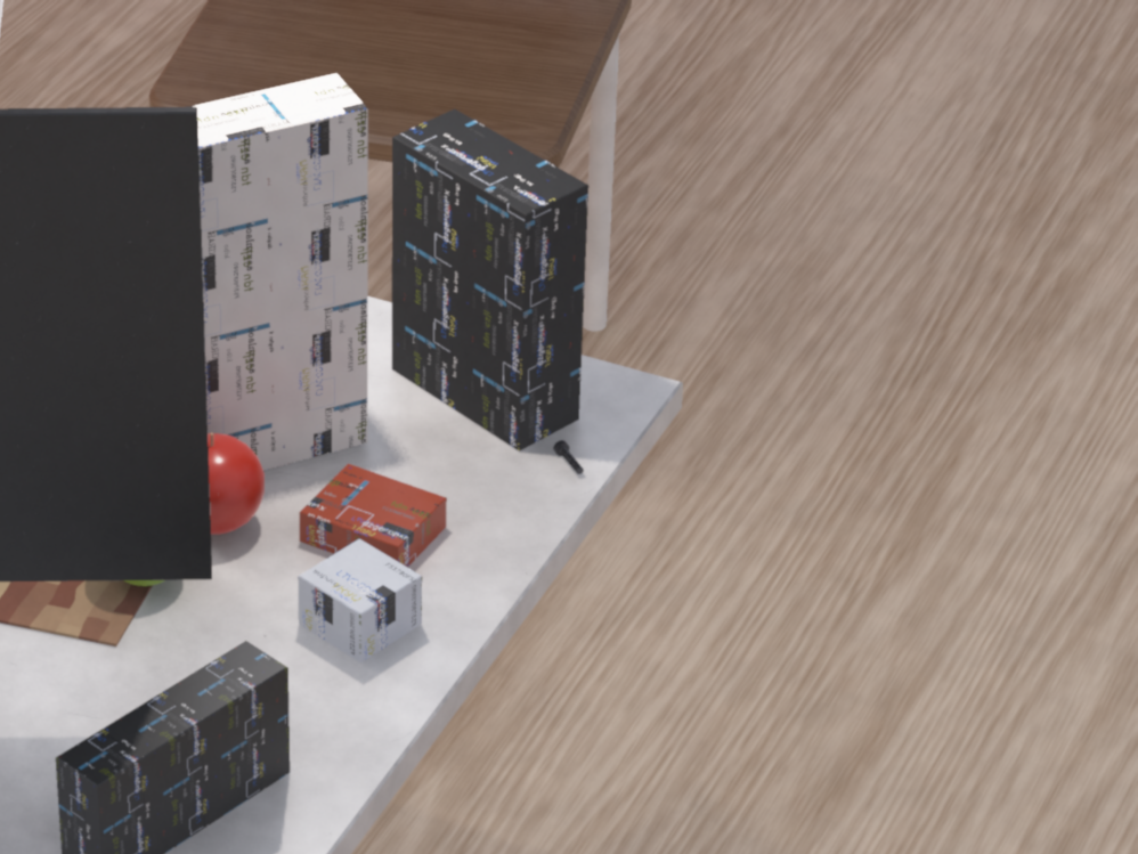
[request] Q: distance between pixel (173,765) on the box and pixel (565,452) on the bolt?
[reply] About 0.51 m
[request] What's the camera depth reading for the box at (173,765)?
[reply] About 2.37 m
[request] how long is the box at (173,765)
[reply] About 0.18 m
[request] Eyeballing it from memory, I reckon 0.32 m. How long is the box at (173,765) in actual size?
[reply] About 0.18 m
